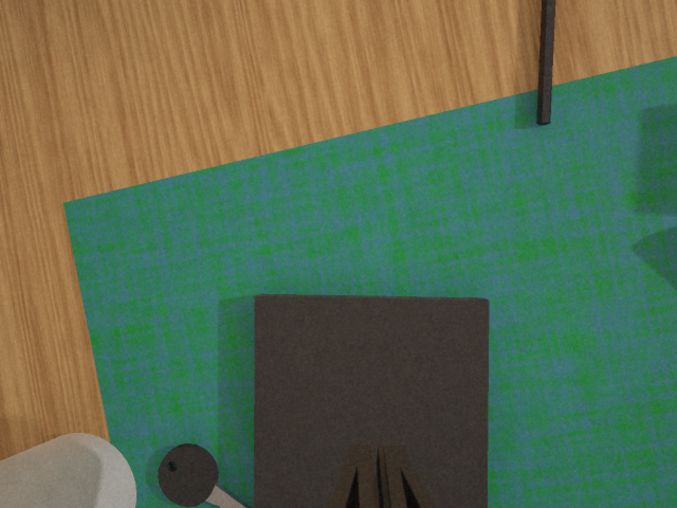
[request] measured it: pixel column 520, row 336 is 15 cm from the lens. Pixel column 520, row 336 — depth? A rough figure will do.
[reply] 15 cm
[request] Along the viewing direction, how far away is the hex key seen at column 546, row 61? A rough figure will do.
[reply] around 14 cm
